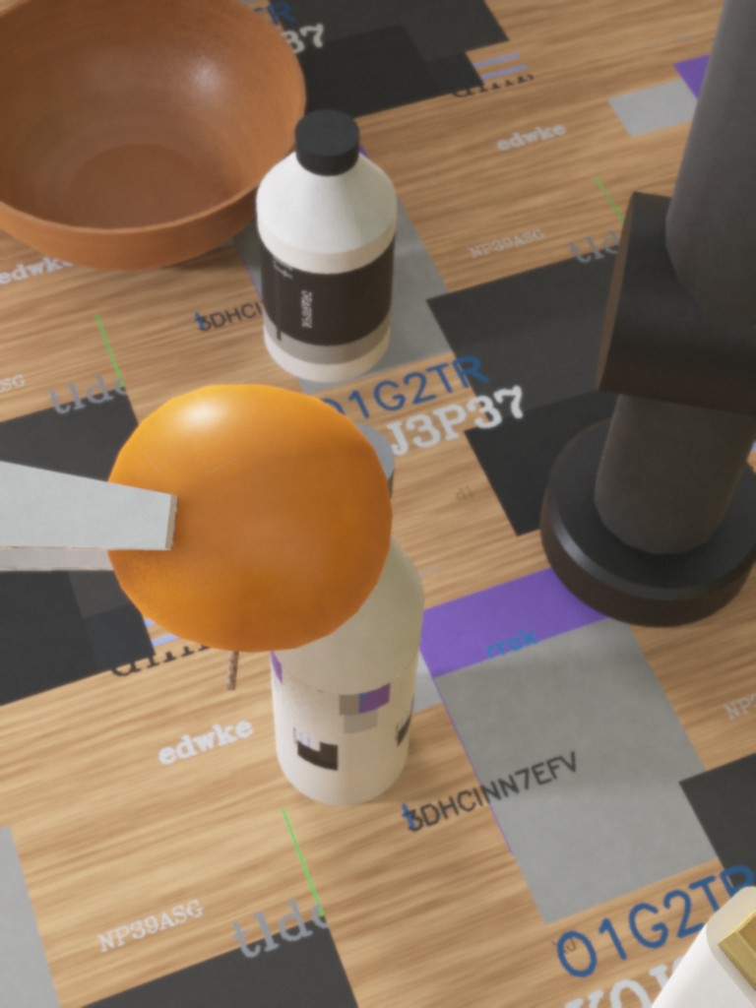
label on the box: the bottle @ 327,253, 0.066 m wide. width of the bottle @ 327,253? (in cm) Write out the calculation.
Actual size = 6.6 cm (from the question)
There's nothing to calculate: the width is 6.6 cm.
